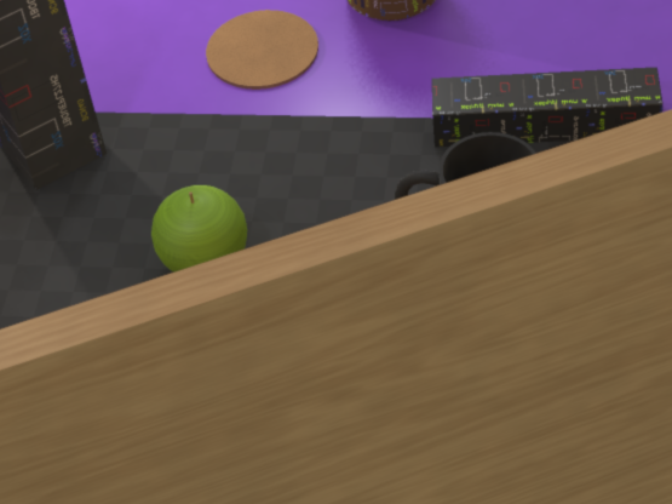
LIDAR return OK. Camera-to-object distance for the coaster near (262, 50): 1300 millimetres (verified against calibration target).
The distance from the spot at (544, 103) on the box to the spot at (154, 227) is 290 millimetres.
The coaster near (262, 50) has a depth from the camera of 1300 millimetres.
